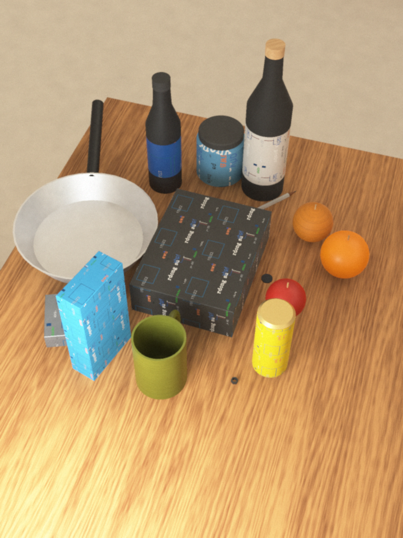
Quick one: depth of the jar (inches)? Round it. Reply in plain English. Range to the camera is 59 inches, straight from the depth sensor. It's 59 inches away.
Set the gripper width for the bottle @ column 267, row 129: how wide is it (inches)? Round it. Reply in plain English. 3 inches
